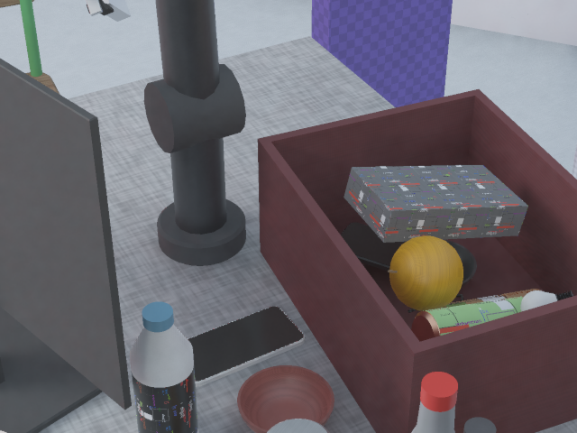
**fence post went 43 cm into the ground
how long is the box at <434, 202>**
19.4 cm

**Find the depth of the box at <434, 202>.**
125.6 cm

